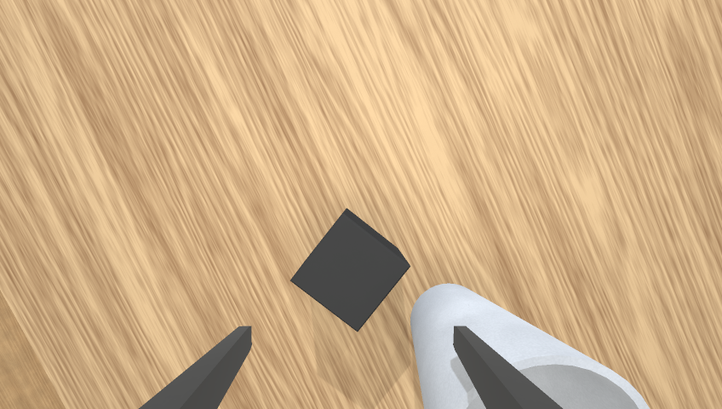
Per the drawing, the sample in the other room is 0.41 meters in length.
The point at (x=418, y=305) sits 0.169 meters from the camera.
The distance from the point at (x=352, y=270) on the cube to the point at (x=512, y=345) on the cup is 0.073 meters.
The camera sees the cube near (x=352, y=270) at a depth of 0.131 meters.
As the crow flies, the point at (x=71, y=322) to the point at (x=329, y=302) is 0.188 meters.
